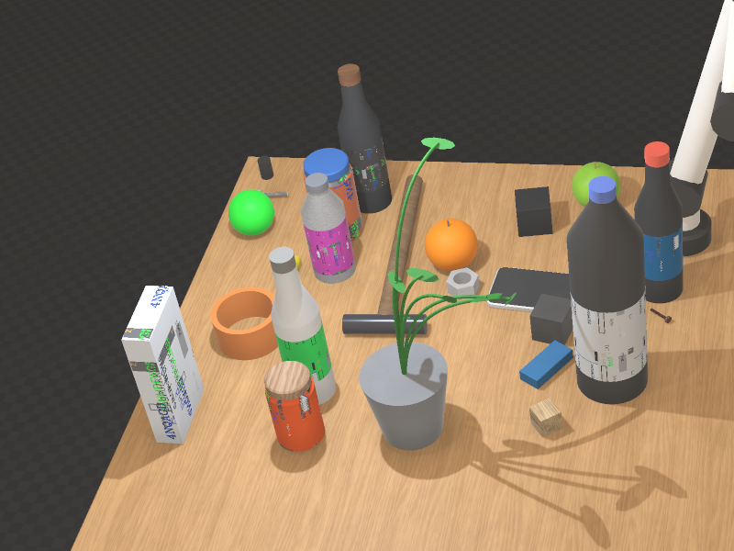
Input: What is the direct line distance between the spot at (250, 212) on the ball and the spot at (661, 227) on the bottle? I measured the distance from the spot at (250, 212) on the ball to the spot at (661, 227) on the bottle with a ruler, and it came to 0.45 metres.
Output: 0.45 metres
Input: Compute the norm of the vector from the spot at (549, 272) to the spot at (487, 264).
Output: 0.07 metres
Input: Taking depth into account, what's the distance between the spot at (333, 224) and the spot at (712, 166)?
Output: 1.14 metres
